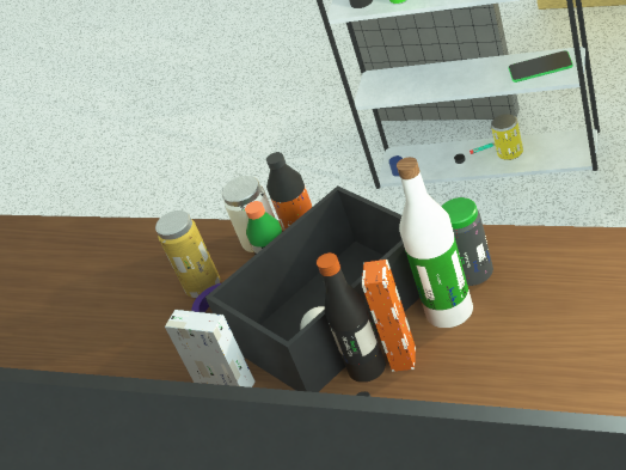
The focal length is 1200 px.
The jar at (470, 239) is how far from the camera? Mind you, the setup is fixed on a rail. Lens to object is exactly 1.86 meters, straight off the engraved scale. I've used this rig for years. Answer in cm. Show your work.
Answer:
Depth ≈ 186.0 cm (given)
No estimate is needed, so the answer is 186.0 cm.
